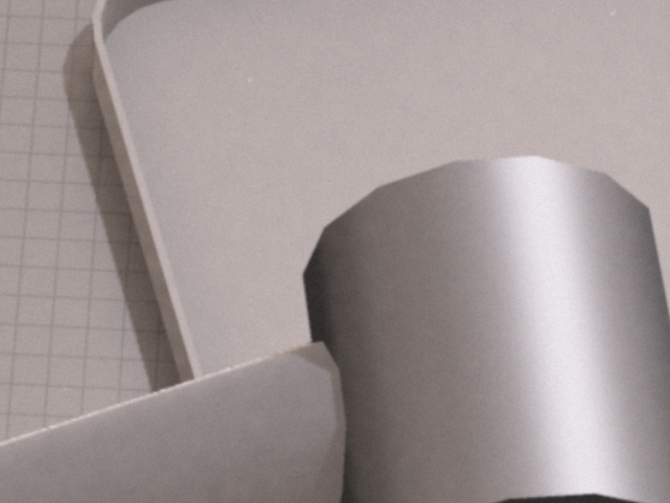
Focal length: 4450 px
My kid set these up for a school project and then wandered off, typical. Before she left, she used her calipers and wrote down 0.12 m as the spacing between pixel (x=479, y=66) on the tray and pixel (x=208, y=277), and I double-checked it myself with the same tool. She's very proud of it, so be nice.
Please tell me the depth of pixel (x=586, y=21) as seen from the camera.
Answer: 1.43 m
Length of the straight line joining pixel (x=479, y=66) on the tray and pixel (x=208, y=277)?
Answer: 0.12 m
